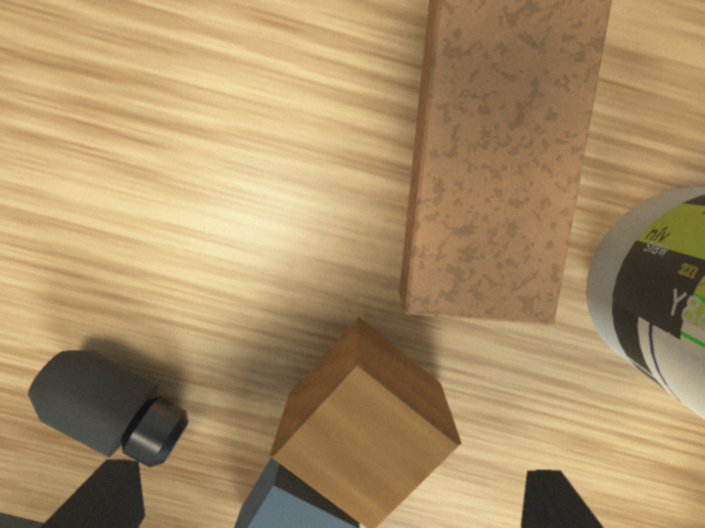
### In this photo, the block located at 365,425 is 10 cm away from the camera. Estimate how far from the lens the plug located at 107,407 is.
11.3 cm.

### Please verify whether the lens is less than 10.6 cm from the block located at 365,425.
yes

